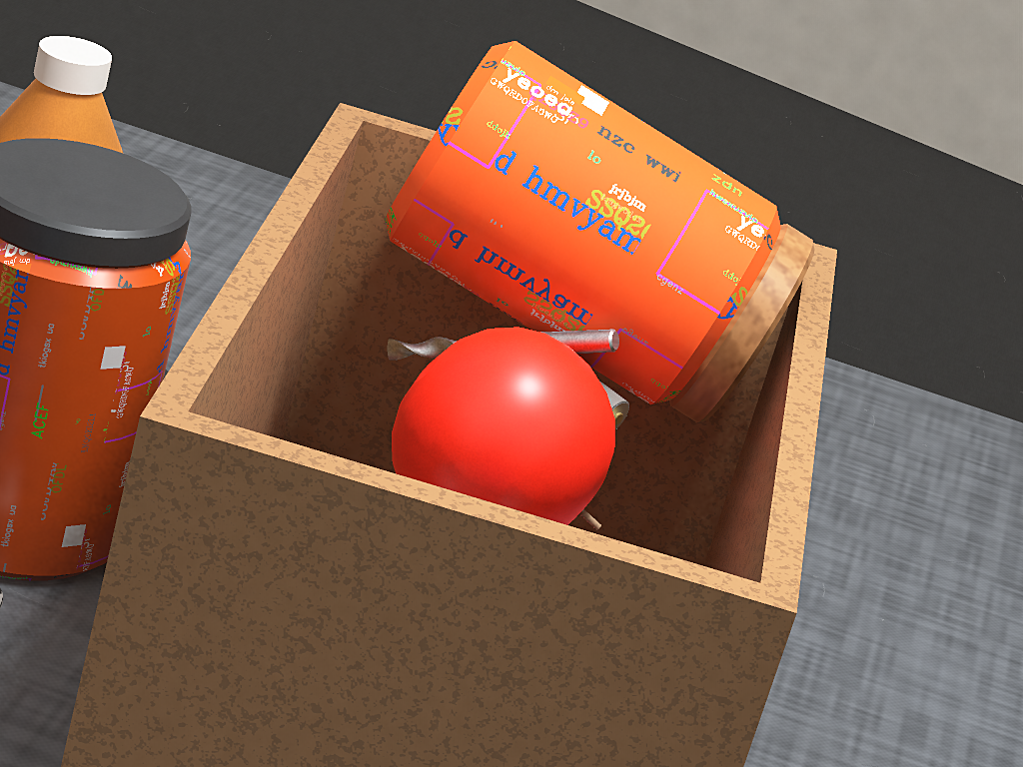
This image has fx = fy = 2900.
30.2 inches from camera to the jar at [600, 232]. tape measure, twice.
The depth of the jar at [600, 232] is 30.2 inches.
